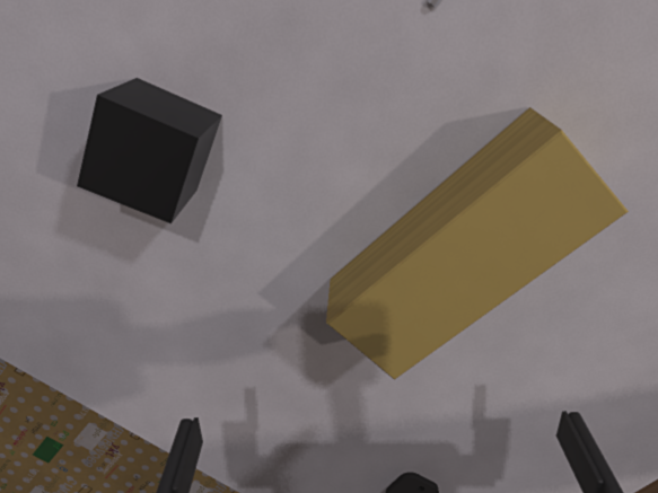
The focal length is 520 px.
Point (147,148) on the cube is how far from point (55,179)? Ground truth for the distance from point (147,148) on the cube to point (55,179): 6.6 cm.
6.6 cm
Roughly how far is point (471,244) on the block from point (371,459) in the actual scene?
15 cm
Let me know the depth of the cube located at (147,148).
16.8 cm
